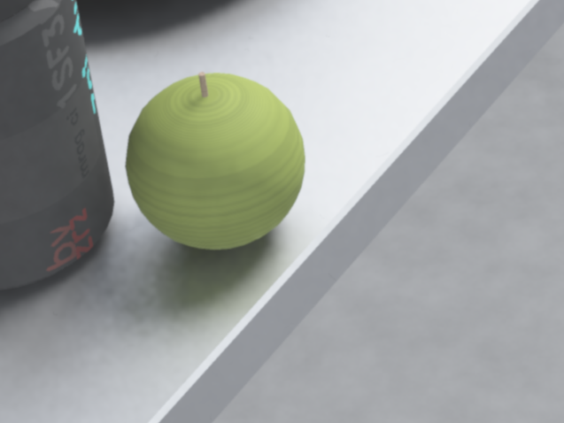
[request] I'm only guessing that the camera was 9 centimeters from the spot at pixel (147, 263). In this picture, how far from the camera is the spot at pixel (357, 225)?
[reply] 99 centimeters
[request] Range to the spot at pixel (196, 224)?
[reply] 93 centimeters
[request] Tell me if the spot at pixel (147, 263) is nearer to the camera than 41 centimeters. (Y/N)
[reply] N
